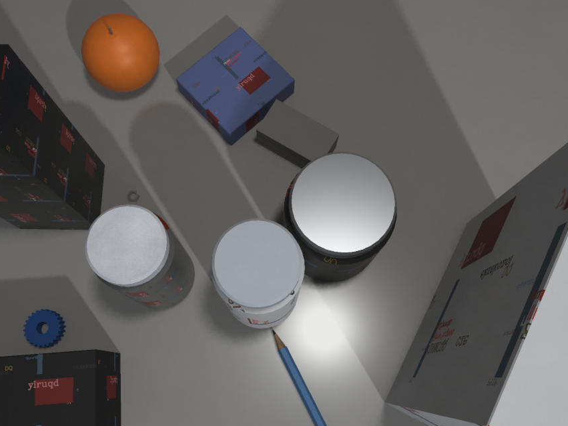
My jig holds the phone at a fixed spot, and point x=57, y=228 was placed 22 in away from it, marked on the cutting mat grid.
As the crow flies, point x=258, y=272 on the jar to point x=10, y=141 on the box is 7 in.
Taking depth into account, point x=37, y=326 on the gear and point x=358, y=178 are 12.2 in apart.
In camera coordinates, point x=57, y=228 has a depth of 22 in.
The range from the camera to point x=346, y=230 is 17.7 in.
